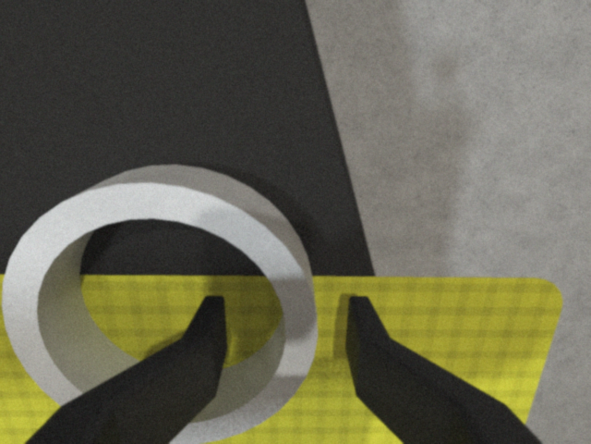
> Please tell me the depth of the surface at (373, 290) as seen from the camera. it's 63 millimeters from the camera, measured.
63 millimeters
